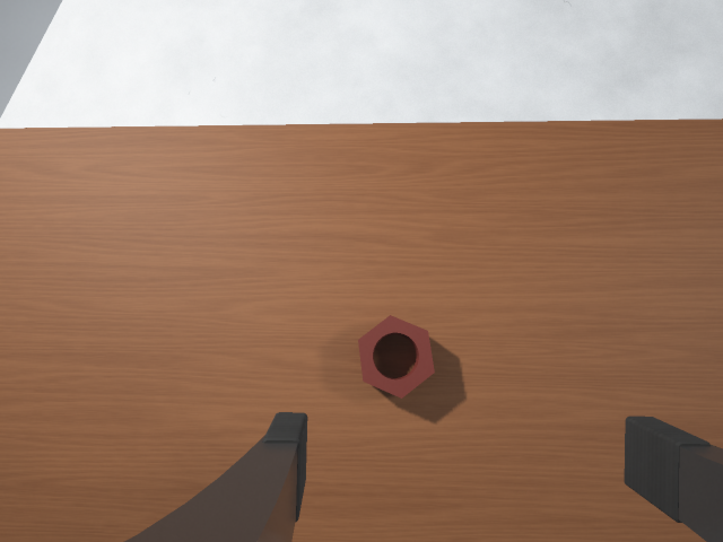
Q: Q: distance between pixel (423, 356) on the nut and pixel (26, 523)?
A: 0.243 metres
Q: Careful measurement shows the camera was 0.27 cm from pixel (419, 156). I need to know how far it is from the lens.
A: About 0.271 metres, going by the photo. Is 0.27 cm a typo?
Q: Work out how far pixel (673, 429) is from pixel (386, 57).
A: 0.268 metres
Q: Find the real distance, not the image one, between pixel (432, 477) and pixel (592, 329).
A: 0.125 metres
